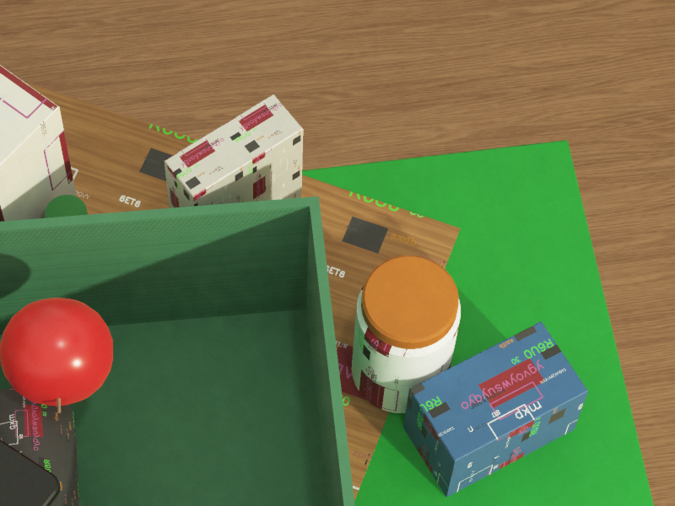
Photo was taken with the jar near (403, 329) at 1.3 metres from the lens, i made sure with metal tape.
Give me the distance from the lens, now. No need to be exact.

1.3 metres

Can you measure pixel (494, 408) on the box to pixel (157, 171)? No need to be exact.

about 0.3 metres

